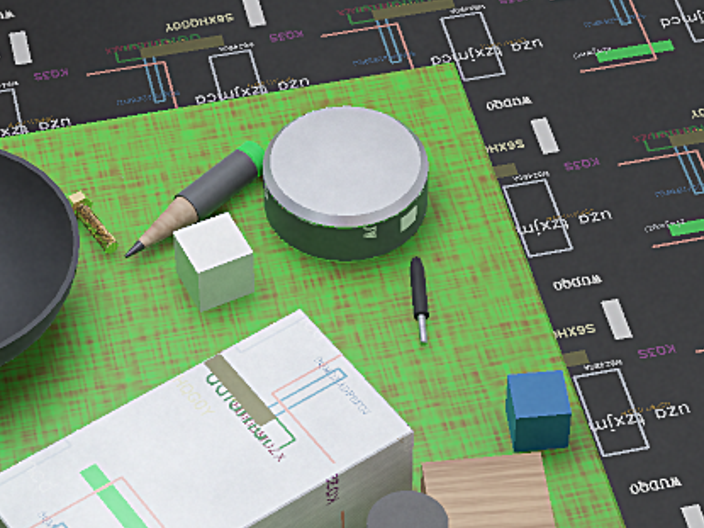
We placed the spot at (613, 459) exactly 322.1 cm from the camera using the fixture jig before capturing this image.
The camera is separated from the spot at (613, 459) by 322.1 cm.
